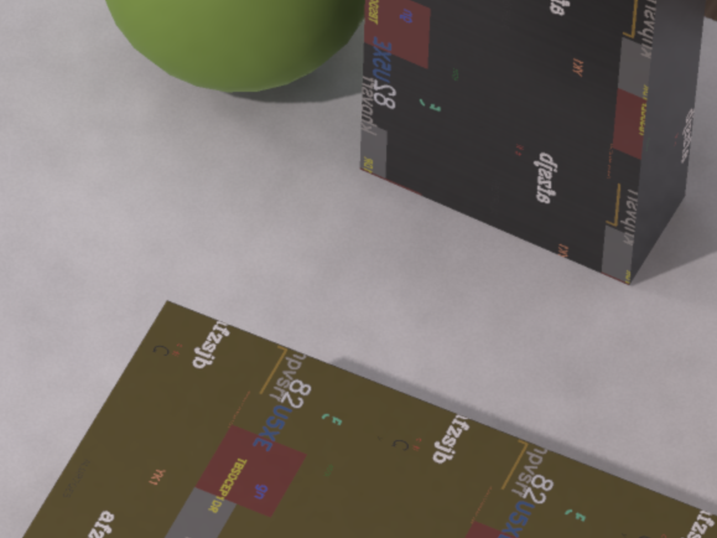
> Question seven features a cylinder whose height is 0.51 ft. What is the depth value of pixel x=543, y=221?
5 ft
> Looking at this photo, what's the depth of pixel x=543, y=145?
5 ft
